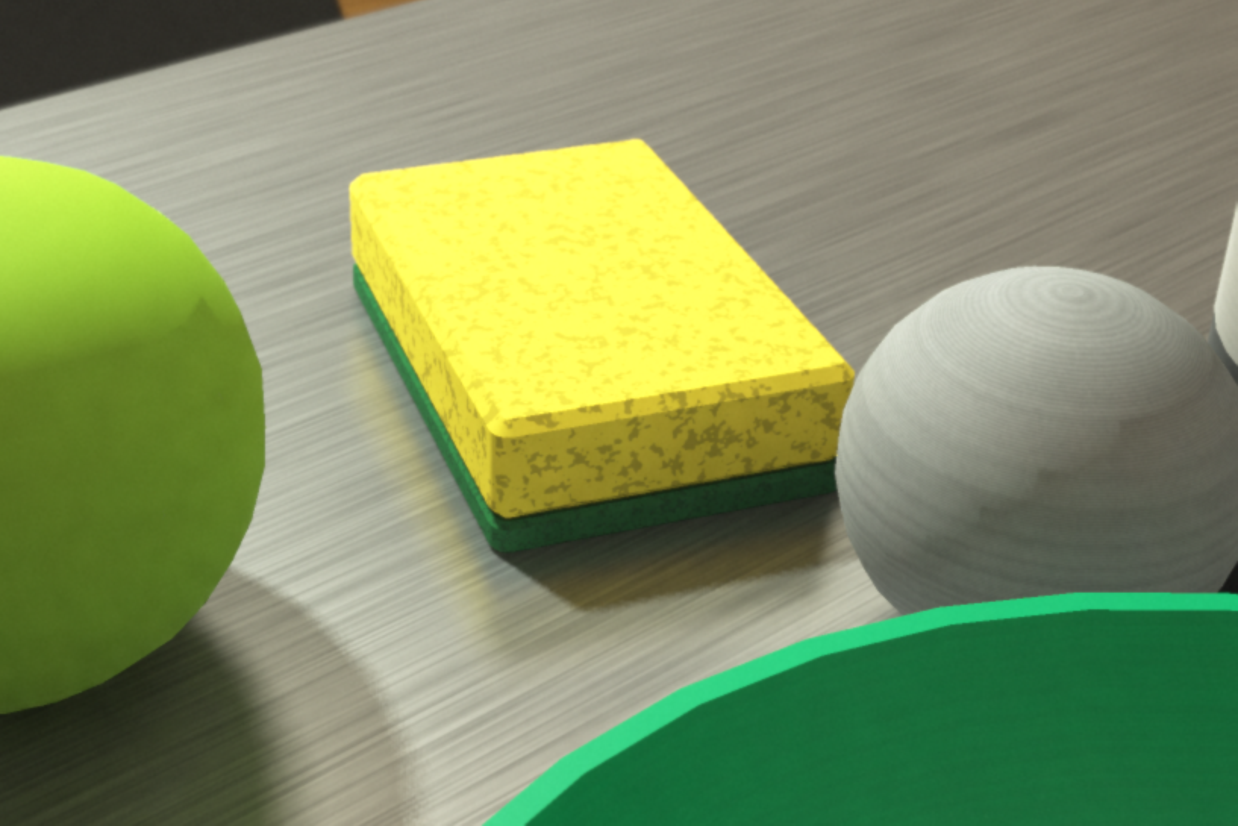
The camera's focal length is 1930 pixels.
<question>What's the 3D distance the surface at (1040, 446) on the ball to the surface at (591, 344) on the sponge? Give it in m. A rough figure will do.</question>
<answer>0.08 m</answer>
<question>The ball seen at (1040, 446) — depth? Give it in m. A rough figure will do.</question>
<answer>0.24 m</answer>
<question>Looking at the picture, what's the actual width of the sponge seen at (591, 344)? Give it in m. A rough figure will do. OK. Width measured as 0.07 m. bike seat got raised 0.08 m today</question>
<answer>0.07 m</answer>
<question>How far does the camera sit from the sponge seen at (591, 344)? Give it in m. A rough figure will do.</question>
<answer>0.31 m</answer>
